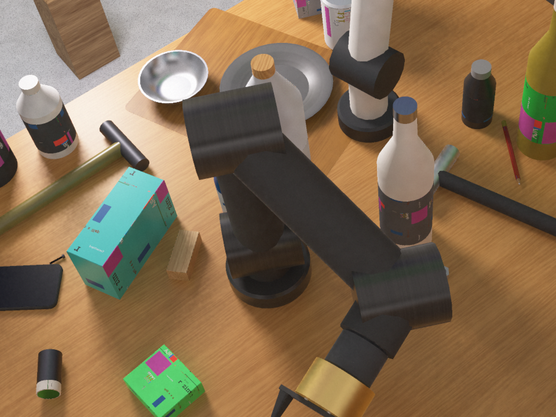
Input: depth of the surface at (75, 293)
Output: 140.1 centimetres.
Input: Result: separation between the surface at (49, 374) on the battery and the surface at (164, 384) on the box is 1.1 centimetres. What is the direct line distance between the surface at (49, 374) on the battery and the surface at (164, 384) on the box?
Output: About 16.2 centimetres, going by the photo. Is 1.1 centimetres a typo?
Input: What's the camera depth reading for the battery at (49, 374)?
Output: 129.4 centimetres.
